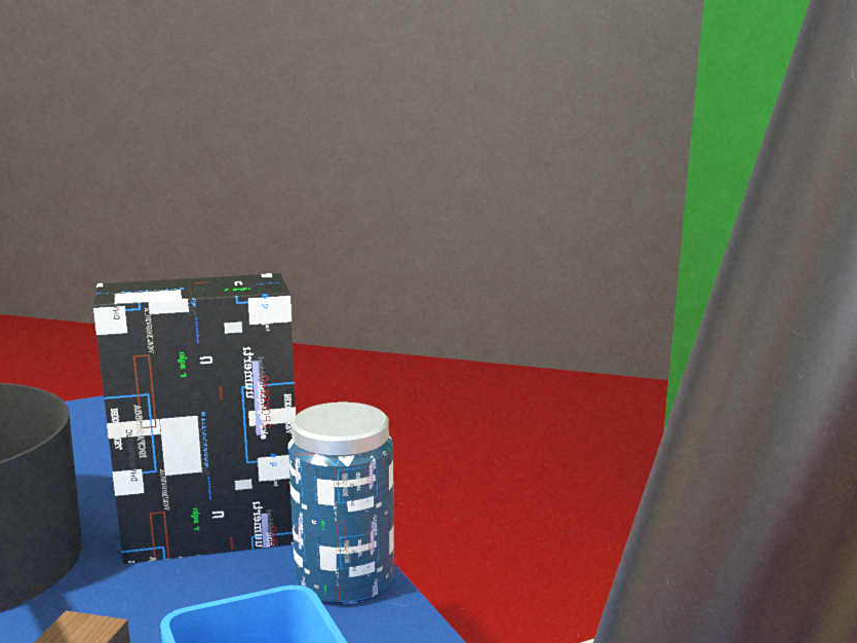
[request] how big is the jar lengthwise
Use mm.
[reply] The overall length of the jar works out to 146 mm.
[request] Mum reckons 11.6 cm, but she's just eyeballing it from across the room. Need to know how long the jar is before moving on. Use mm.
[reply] The longest visible dimension of the jar is 146 mm.
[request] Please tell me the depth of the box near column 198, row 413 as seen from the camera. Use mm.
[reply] In camera coordinates, the box near column 198, row 413 has a depth of 784 mm.
